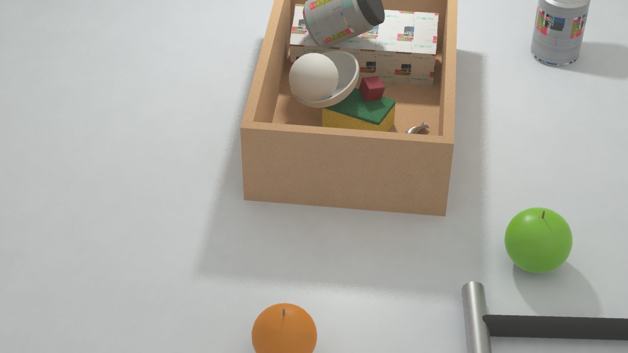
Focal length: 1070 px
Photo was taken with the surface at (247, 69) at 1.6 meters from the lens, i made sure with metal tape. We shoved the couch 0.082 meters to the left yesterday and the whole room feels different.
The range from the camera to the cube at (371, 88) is 1.4 meters.
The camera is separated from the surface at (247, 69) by 1.6 meters.
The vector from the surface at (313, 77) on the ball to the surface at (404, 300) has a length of 0.3 meters.
